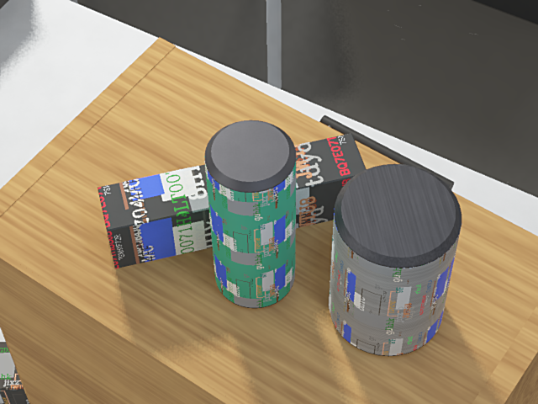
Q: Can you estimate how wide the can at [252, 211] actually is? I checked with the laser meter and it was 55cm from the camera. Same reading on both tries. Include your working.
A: Distance from the camera = 55.0 cm (your figure)
Opposite edges: (209, 214), (295, 214)
Span in the image = 295 − 209 = 86 px
Focal length ≈ 1170 px
Actual span = distance from the camera × span in the image / focal length = 55.0 × 86 / 1170 = 4.0 cm
